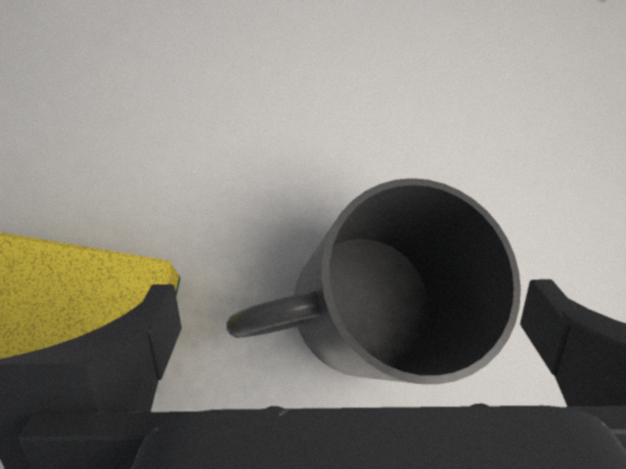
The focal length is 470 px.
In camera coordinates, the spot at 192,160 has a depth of 27 cm.
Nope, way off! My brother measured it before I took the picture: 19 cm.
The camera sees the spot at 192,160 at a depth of 19 cm.
